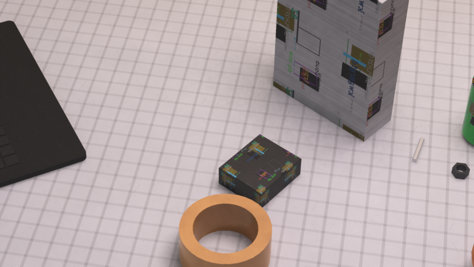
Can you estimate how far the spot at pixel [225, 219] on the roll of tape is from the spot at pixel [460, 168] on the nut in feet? ~1 ft.
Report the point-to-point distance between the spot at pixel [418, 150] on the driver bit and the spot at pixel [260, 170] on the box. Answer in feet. ~0.7 ft.
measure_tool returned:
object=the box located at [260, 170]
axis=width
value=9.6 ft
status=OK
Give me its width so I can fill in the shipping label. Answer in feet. That 9.6 ft doesn't fit this picture. I'd estimate 0.3 ft.
